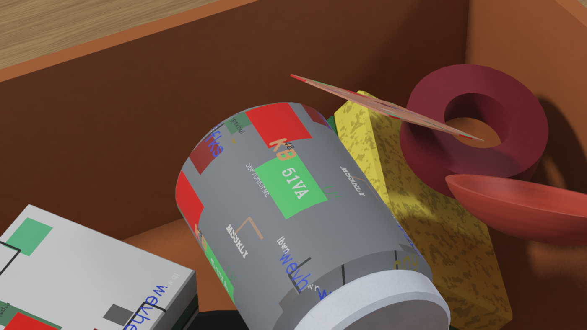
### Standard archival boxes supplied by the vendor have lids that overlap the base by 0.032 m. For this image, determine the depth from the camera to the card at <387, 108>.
Roughly 0.651 m

